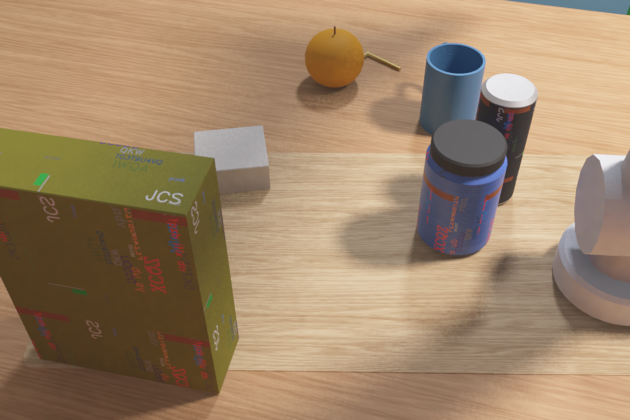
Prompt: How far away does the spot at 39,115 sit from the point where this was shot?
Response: 88.2 centimetres

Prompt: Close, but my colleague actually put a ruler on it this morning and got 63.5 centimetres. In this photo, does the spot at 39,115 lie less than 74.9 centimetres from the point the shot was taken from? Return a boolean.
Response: true

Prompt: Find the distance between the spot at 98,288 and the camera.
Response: 38.5 centimetres

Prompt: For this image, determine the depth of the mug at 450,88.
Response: 57.3 centimetres

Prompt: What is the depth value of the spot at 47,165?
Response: 35.4 centimetres

